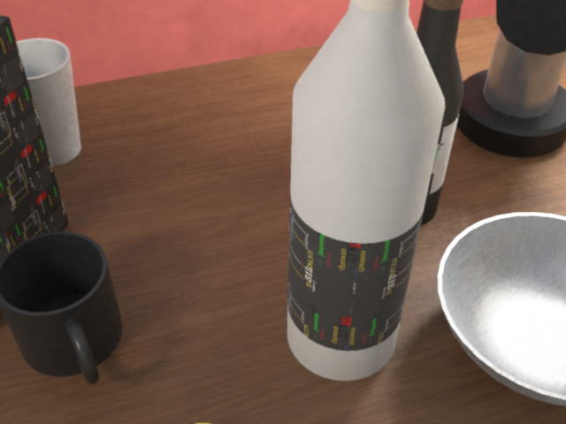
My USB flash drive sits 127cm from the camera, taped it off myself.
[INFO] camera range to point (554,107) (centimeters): 74
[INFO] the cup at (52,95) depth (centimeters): 66
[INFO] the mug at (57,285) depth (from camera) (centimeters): 58
